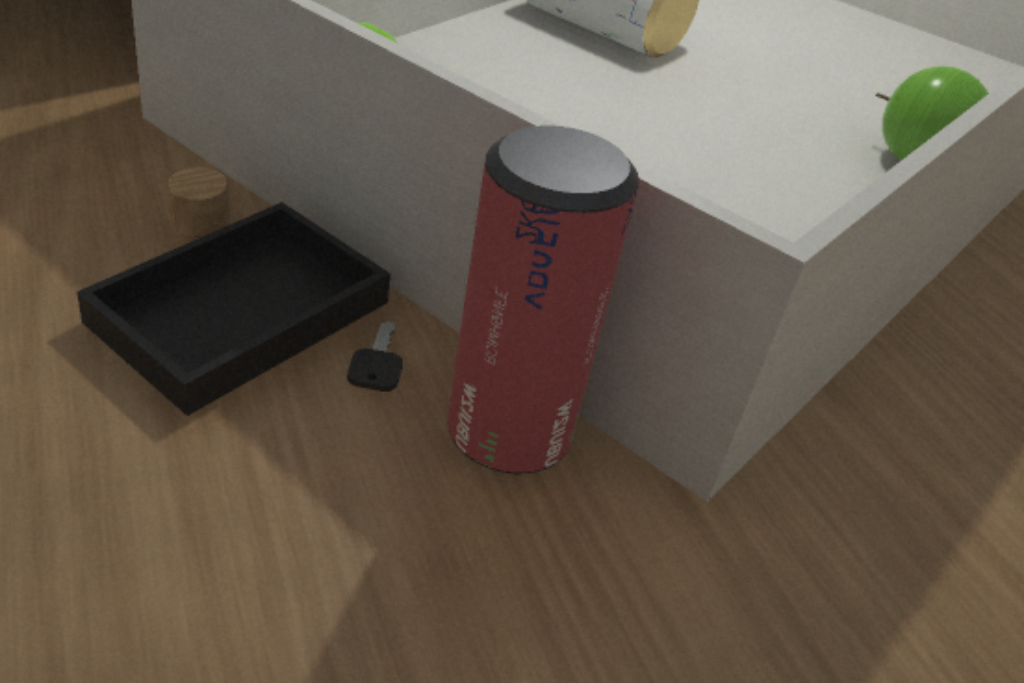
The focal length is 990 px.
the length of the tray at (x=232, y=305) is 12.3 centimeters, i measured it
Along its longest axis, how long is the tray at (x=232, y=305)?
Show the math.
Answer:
Actual size ≈ 12.3 cm, as given
No estimate is needed, so the answer is 12.3 cm.
